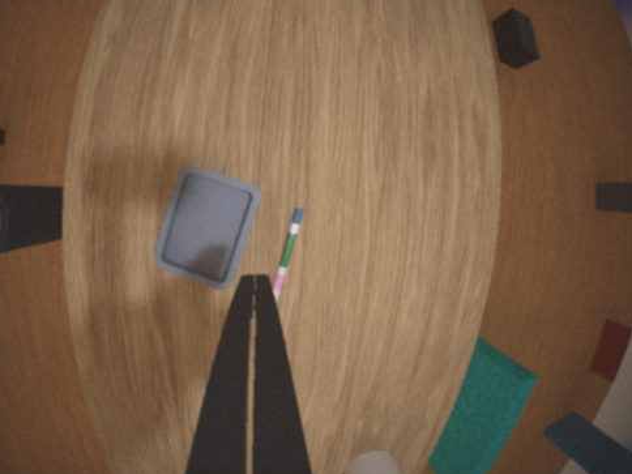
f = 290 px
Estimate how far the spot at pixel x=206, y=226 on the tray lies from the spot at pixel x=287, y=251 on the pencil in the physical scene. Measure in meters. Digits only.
0.08

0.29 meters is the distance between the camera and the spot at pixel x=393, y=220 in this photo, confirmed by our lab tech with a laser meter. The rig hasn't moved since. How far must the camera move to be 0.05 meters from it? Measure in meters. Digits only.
0.24

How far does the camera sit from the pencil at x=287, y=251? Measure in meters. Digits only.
0.27

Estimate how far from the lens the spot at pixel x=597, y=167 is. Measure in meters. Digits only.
1.46

